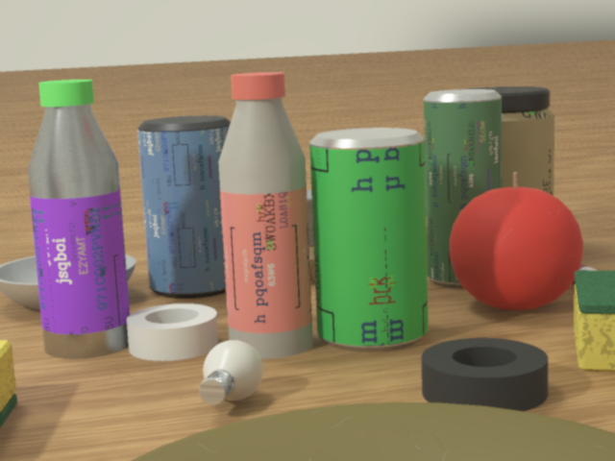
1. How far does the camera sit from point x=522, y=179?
78.2 centimeters
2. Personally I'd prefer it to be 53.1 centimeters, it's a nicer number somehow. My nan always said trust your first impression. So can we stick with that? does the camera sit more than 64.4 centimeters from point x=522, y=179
yes
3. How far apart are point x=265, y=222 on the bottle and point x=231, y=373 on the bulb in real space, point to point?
10.1 centimeters
